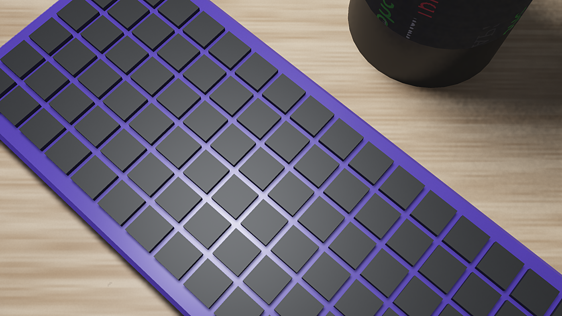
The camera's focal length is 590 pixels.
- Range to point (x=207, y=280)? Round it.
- 10 in
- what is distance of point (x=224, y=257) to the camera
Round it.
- 11 in
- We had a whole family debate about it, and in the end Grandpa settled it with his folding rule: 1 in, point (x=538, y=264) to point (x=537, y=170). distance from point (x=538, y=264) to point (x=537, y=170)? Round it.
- 1 in
